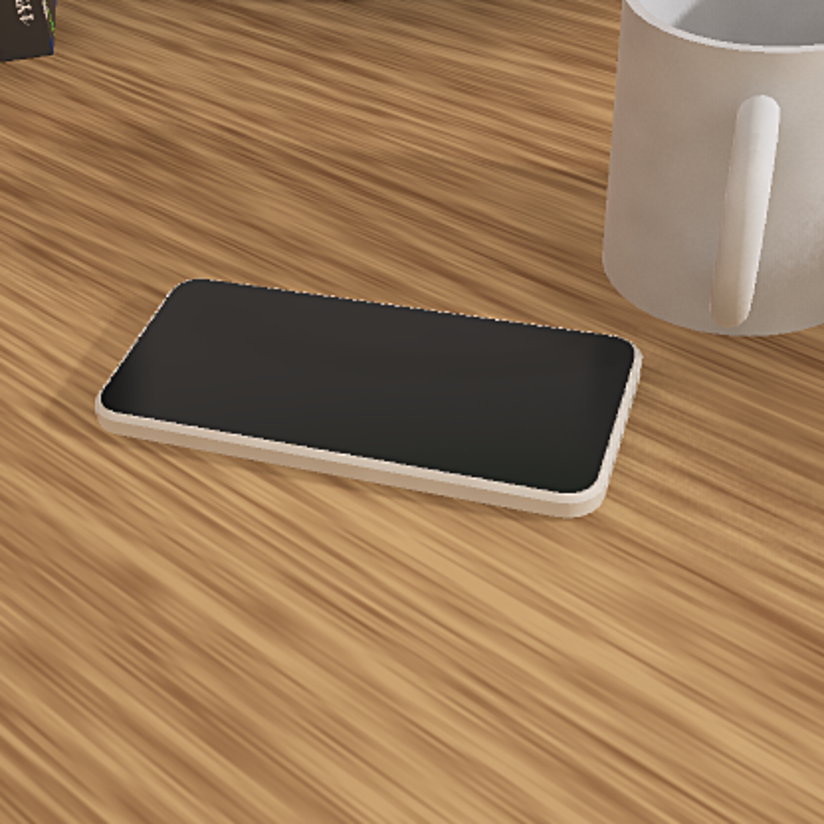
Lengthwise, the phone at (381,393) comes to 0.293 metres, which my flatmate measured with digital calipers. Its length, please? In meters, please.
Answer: The stated value is 0.293 metres.
